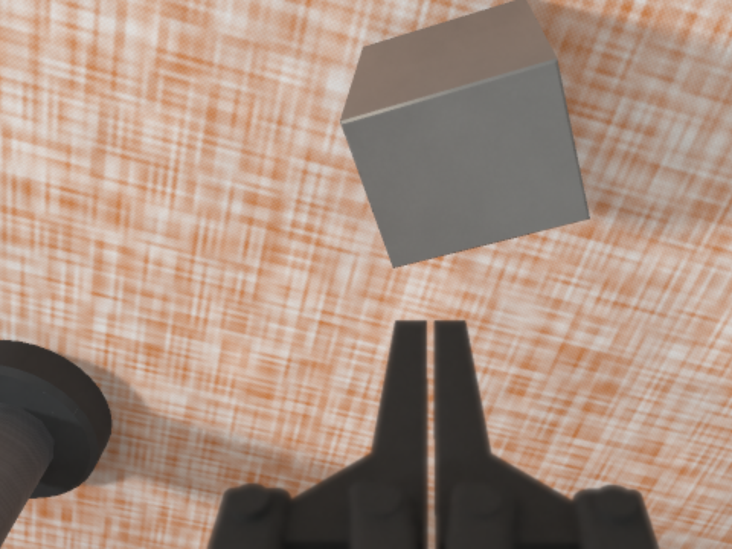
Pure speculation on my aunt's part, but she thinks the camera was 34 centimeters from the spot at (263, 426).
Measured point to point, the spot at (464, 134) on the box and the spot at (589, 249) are 13.8 centimeters apart.
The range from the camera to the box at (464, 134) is 22.2 centimeters.
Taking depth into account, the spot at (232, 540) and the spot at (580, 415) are 32.9 centimeters apart.
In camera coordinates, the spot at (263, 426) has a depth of 40.4 centimeters.
